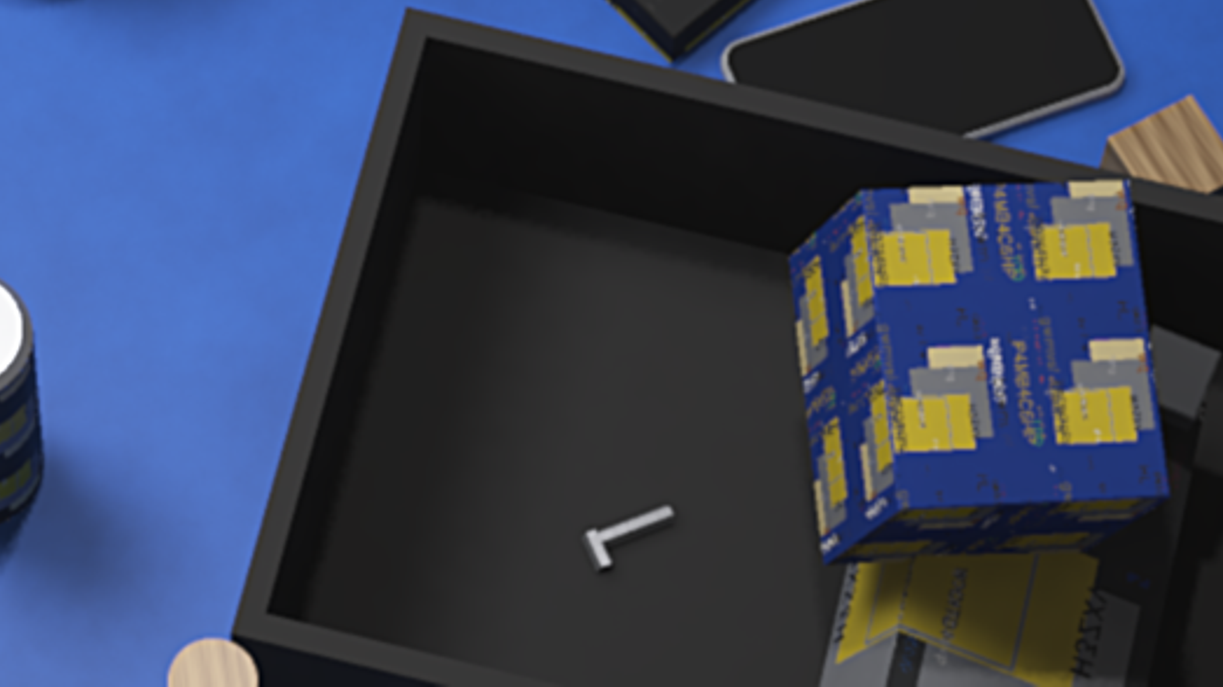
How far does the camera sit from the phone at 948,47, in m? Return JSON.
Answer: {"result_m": 2.38}
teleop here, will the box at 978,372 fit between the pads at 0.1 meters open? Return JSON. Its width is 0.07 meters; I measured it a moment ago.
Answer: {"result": true}
